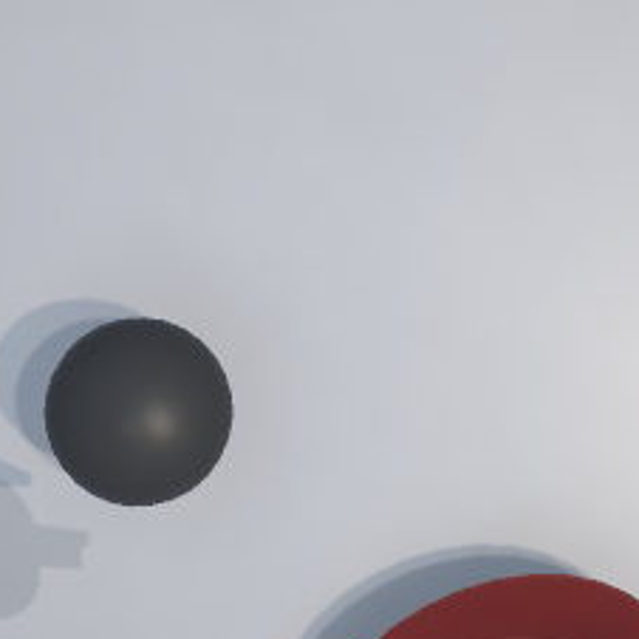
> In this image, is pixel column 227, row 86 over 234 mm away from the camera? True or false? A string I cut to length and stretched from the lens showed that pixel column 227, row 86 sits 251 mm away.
true
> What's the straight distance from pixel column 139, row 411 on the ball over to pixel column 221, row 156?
104 mm
